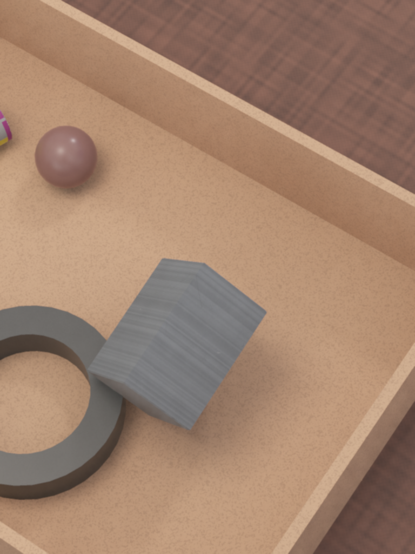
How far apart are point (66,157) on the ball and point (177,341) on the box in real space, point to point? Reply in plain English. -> My estimate is 17.3cm.
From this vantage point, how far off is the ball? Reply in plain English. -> It's roughly 98.4cm from the lens.
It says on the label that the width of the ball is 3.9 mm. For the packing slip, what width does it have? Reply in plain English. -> Roughly 3.9cm. The 3.9 mm figure must have the wrong number or unit.
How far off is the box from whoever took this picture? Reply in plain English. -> The box sits about 87.1cm away.
